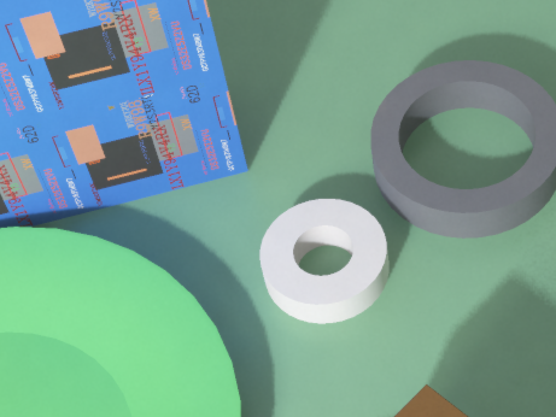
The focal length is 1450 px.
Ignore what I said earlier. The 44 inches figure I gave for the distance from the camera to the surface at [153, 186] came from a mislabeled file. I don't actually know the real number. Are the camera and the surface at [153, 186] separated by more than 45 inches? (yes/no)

No.

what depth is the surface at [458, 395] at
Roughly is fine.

Roughly 29 inches.

